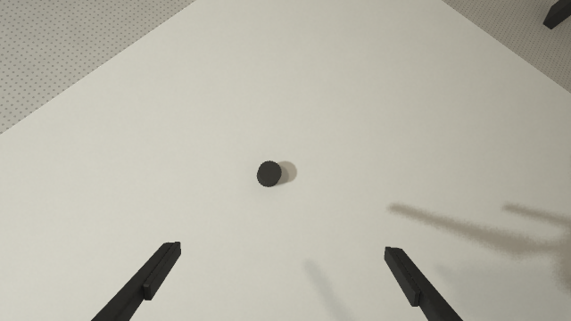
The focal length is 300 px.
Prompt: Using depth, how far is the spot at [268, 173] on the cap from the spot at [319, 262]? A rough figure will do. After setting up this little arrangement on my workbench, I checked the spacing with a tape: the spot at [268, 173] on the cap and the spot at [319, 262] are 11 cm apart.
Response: The stated value is 11 cm.

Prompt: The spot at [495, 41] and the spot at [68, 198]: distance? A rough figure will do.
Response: It comes to 65 cm.

